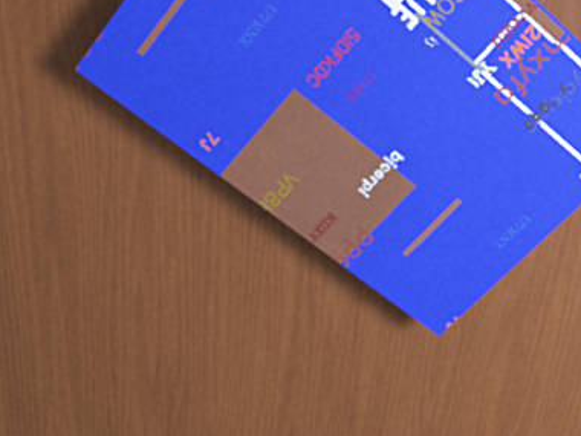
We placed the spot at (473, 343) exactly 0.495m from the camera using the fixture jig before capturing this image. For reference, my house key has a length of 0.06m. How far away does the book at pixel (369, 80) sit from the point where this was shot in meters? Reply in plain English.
The book at pixel (369, 80) is at a depth of 0.408m.
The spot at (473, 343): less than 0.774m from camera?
yes
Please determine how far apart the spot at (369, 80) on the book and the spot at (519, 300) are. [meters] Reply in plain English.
The Euclidean distance from the spot at (369, 80) on the book to the spot at (519, 300) measures 0.163m.
